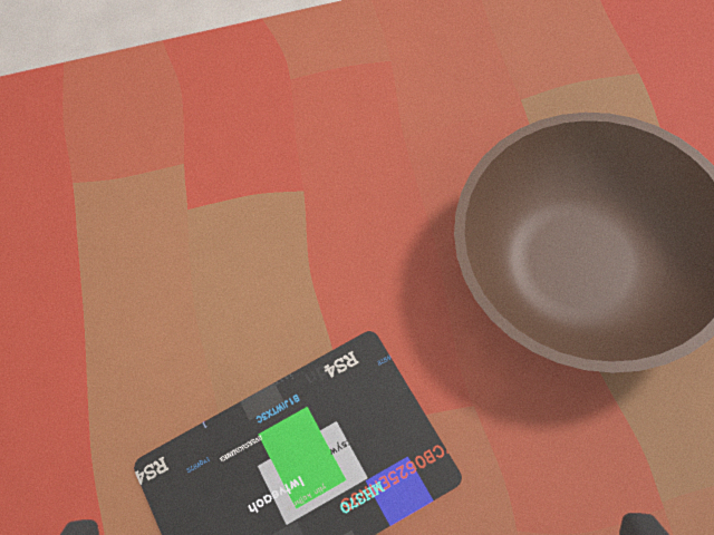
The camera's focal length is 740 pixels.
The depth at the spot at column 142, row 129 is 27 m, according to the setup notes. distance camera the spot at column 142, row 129 That 27 m doesn't fit this picture. I'd estimate 26.9 cm.
